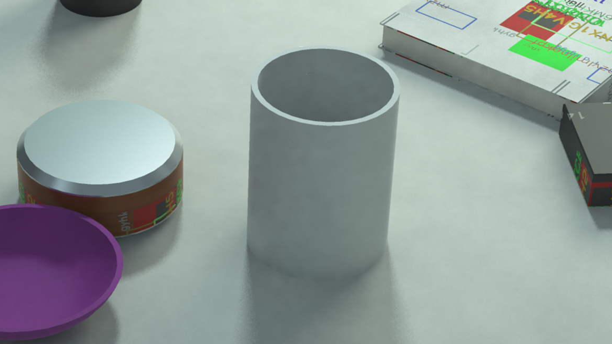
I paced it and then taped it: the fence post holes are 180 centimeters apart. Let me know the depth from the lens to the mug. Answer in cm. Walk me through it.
Real size ≈ 7.0 cm
Edge pixels: (249, 160), (393, 165)
Size in pixels = sqrt((393 - 249)^2 + (165 - 160)^2) = 144 px
Focal length ≈ 1800 px
Depth = focal length * real size / size in pixels = 1800 * 7.0 / 144 = 87.5 cm
